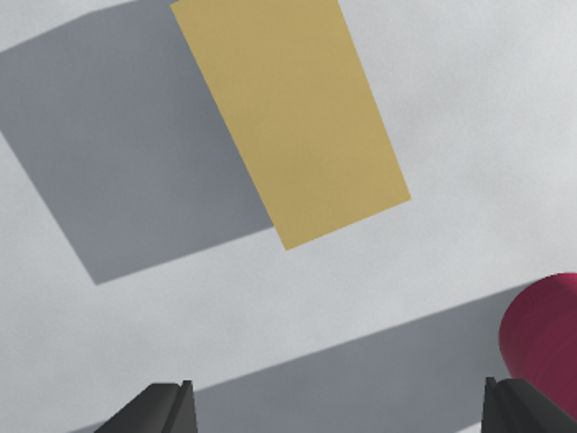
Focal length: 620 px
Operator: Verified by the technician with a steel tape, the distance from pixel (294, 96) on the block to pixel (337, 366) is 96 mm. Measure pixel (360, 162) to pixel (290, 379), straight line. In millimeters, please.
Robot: 86
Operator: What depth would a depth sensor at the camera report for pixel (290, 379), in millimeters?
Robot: 207
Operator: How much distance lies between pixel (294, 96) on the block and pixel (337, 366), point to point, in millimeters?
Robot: 96
